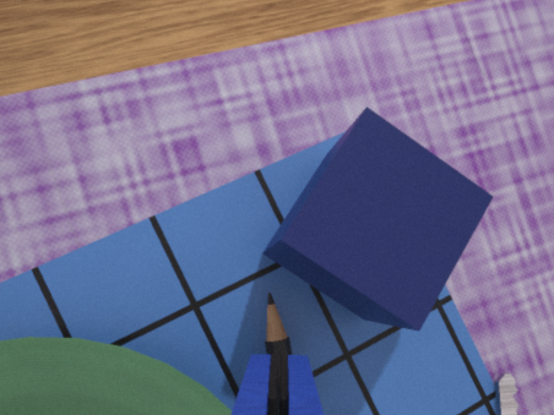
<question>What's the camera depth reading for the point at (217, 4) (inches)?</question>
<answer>Roughly 44.9 in.</answer>
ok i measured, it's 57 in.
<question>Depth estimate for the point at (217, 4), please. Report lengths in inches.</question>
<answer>That's 57 in.</answer>
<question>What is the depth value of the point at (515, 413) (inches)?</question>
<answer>8.9 in from the camera.</answer>
